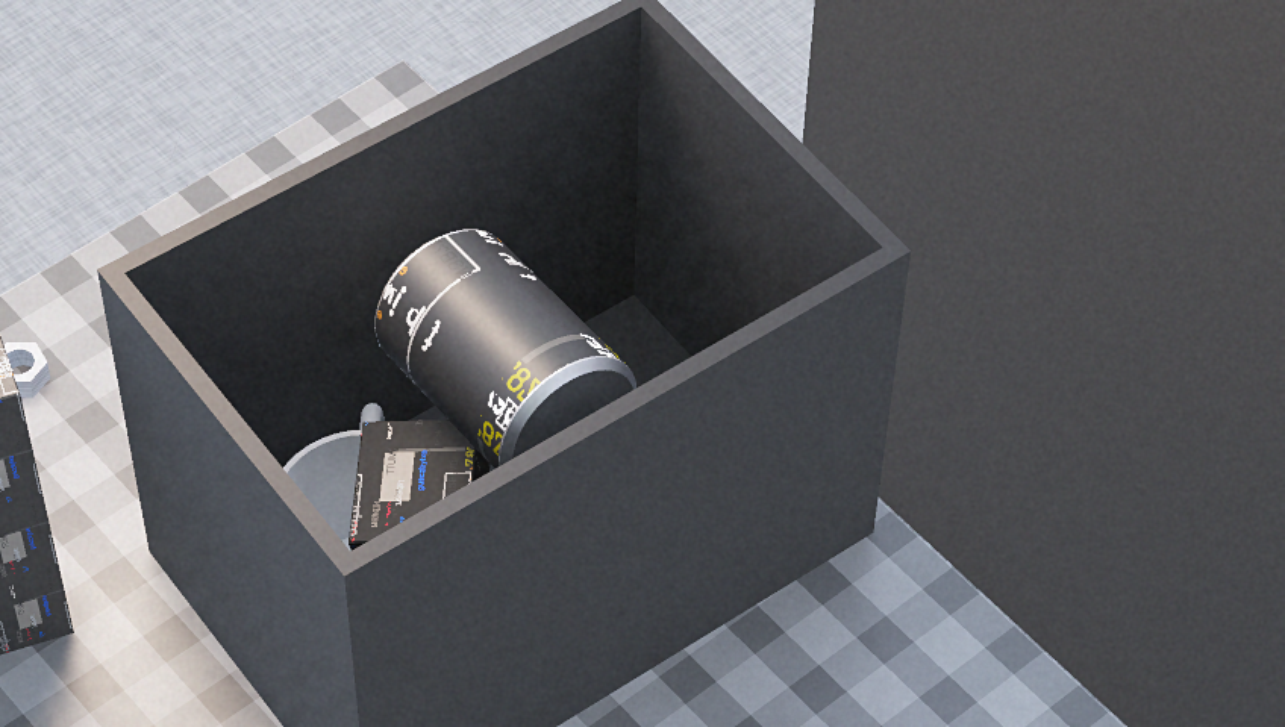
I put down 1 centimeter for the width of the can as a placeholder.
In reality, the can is 7 centimeters wide.
